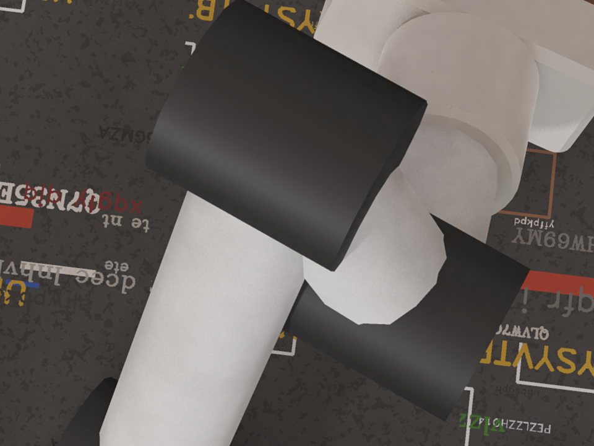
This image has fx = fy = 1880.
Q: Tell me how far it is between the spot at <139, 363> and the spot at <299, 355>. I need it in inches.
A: The spot at <139, 363> and the spot at <299, 355> are 11.1in apart.
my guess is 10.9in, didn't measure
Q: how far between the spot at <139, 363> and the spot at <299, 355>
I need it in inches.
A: As the crow flies, the spot at <139, 363> to the spot at <299, 355> is 11.1in.
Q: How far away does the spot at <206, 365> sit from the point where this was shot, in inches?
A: The camera depth at the spot at <206, 365> is 27.7in.
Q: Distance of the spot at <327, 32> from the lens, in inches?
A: The distance between the lens and the spot at <327, 32> is 32.1in.
